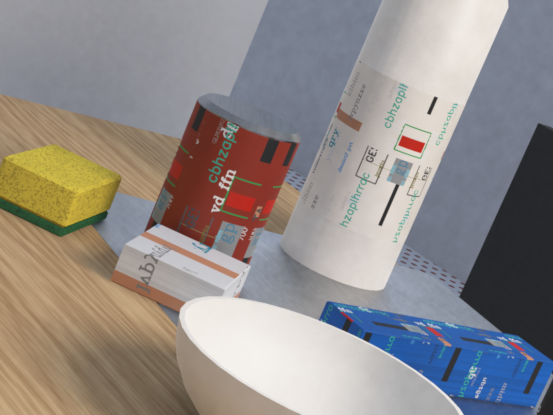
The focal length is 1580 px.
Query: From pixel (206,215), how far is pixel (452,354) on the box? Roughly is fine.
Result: Approximately 18 centimeters
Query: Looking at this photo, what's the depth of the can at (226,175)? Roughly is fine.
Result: Approximately 102 centimeters
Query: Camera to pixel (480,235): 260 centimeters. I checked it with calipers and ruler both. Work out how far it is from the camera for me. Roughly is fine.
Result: 260 centimeters
